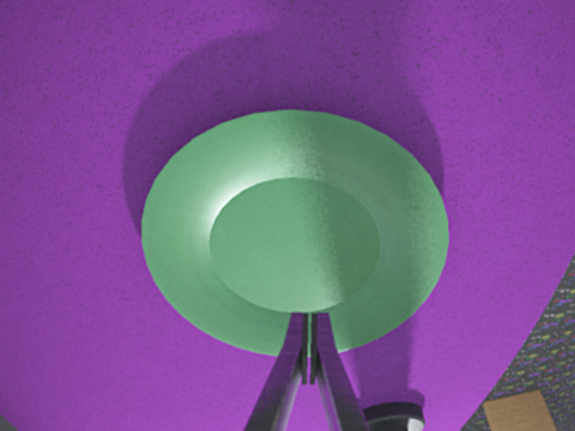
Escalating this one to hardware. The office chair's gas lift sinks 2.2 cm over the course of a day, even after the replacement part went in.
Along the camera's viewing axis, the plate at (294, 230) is 21.4 cm out.
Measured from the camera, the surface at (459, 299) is 24.9 cm away.
